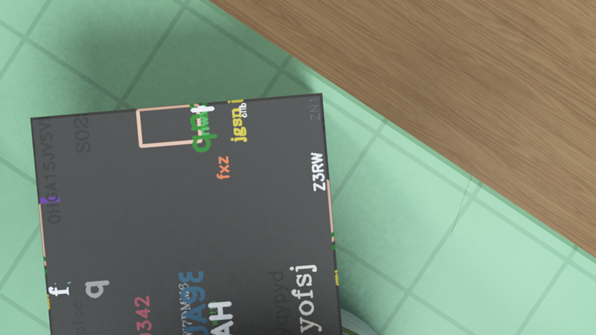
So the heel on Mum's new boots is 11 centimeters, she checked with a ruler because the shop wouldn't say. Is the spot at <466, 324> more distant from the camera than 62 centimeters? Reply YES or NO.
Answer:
NO
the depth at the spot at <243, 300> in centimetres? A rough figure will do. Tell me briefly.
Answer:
It's about 30 centimeters away.
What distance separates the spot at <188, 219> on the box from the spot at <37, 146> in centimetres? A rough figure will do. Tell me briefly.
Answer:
Somewhere around 5 centimeters.
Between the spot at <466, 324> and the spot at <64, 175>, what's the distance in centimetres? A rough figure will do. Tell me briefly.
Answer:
About 18 centimeters.
